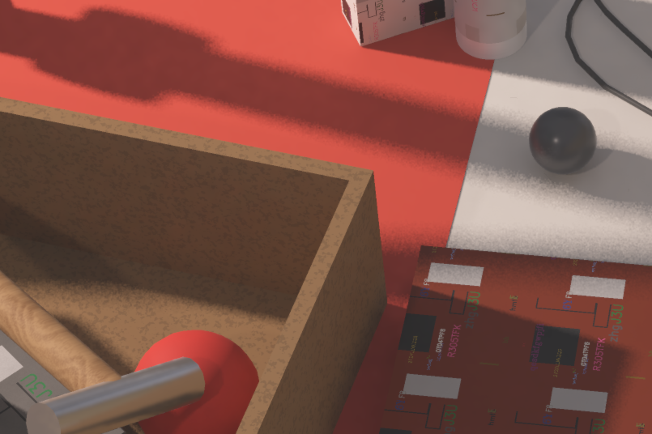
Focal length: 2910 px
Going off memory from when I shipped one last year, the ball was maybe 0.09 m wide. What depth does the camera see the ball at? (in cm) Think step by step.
Physical size ≈ 4.2 cm
Edges: (539, 164), (586, 116)
Apparent size = √((586 − 539)² + (164 − 116)²) = 67 px
Depth = focal length × physical size / apparent size = 2910 × 4.2 / 67 = 182.4 cm
